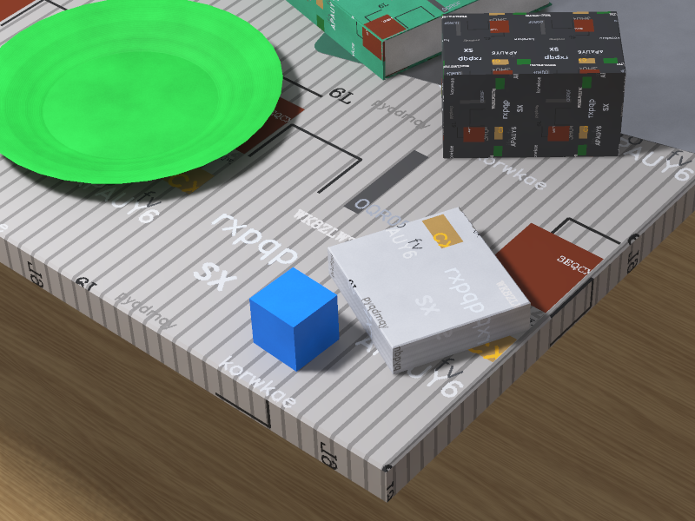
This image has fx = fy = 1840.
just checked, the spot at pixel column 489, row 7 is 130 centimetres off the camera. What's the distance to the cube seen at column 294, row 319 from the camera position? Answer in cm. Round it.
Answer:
105
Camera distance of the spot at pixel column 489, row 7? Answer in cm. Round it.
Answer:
130
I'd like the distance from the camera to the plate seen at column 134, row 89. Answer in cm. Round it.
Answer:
127
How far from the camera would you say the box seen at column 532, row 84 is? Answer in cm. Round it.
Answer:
117
